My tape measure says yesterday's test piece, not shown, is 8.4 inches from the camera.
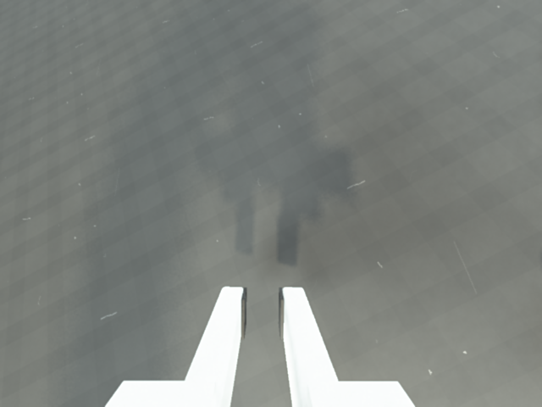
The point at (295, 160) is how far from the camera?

10 inches

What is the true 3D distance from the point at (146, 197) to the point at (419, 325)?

8 inches

